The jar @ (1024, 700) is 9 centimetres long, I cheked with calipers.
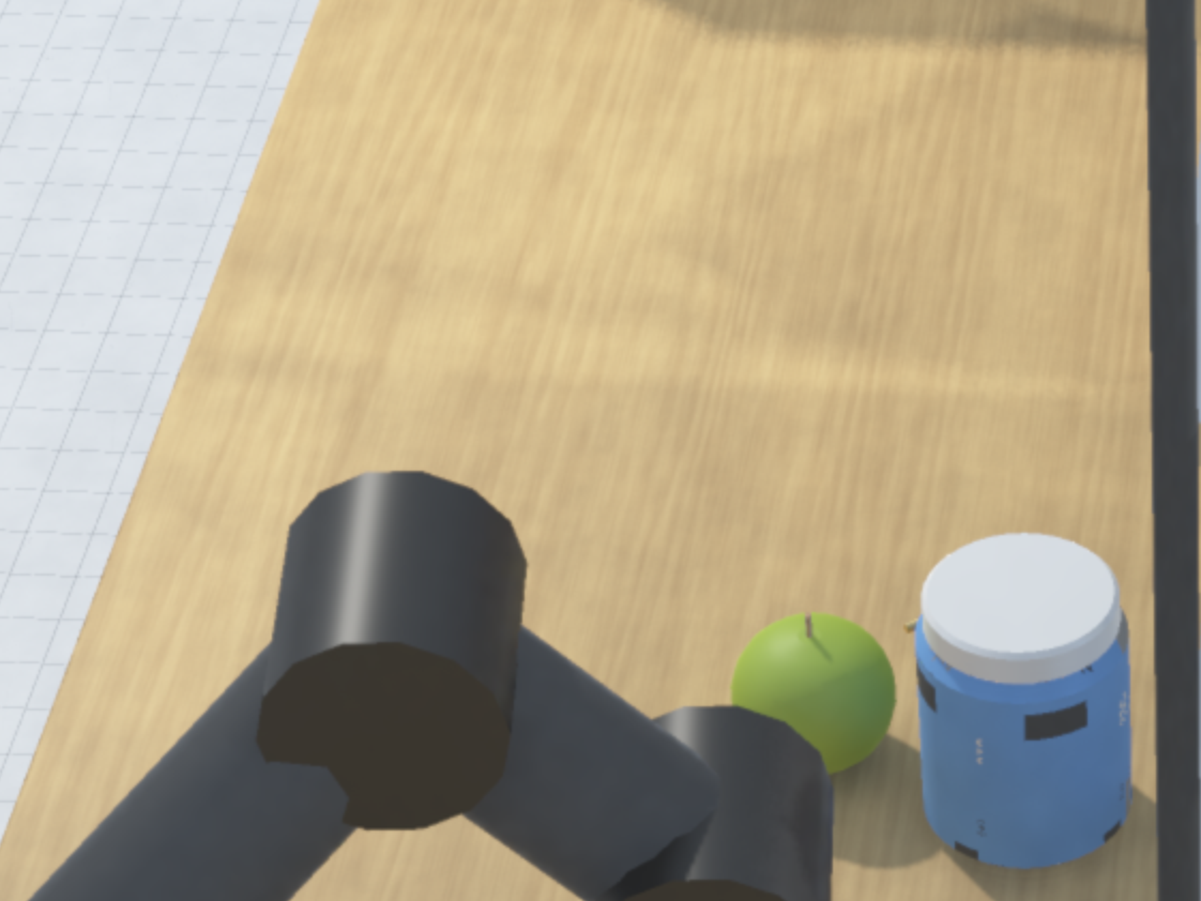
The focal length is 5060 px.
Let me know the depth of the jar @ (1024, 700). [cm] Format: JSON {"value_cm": 133}
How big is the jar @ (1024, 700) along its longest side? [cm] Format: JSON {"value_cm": 9}
